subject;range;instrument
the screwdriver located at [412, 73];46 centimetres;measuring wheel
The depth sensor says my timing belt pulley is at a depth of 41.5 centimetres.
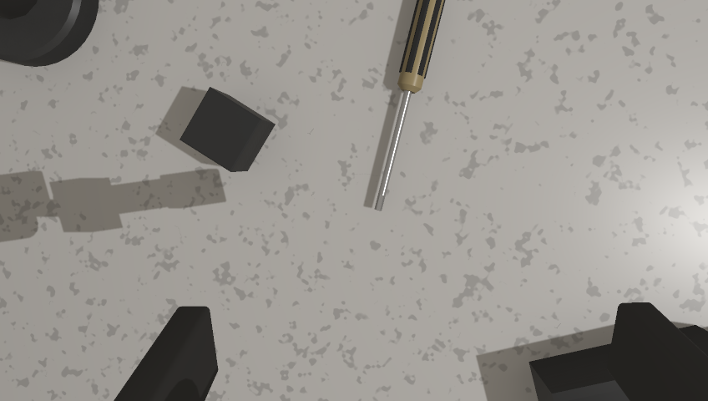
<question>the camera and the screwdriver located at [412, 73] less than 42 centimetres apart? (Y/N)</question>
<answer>N</answer>
